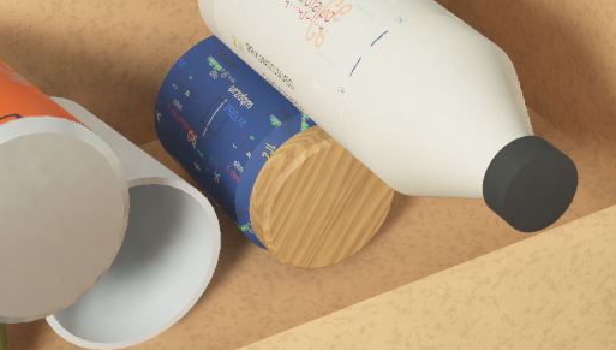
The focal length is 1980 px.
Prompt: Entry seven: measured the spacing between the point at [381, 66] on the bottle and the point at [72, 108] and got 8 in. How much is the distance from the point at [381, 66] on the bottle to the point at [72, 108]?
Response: 8 in

